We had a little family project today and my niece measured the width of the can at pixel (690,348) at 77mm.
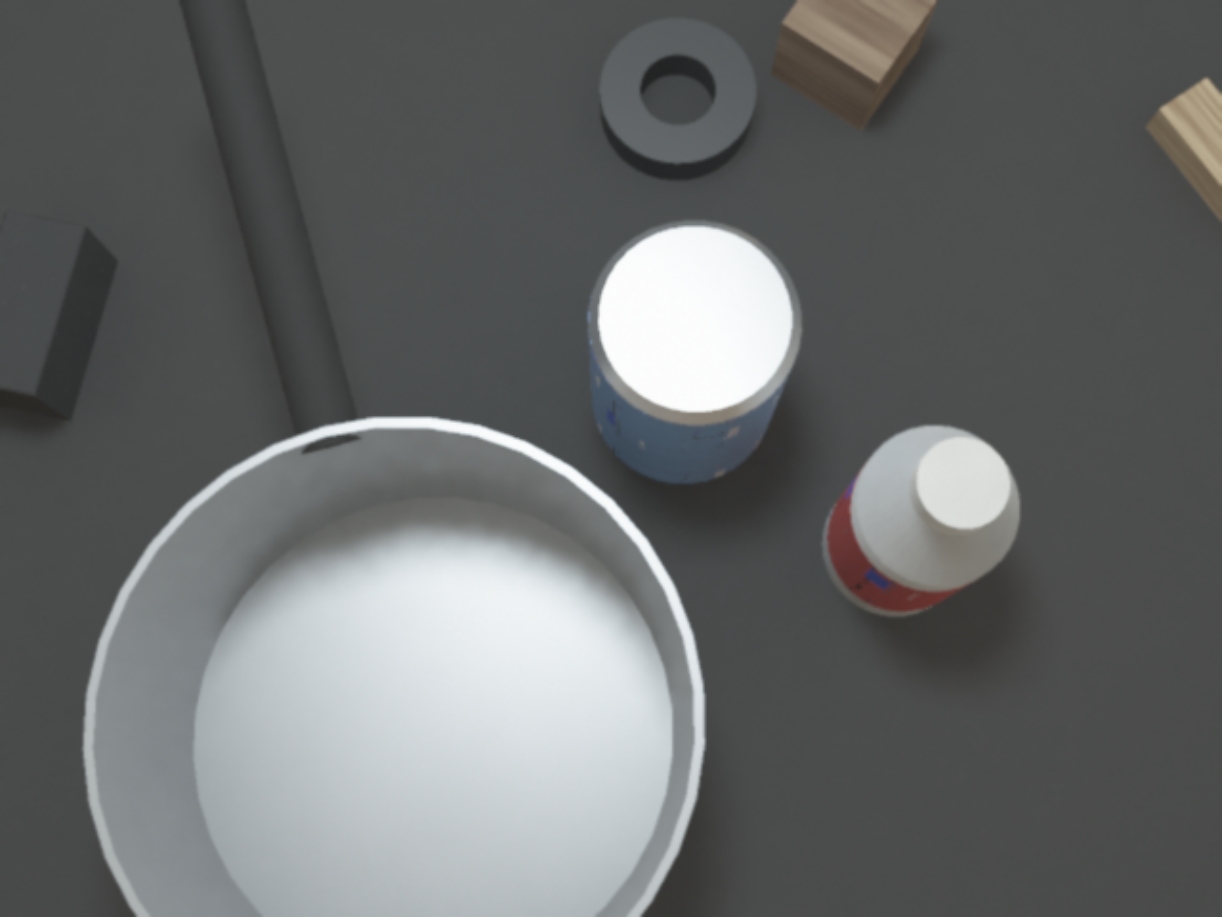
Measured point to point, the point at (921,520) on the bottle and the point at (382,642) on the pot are 244mm apart.
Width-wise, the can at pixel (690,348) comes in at 77mm.
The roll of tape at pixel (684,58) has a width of 70mm.
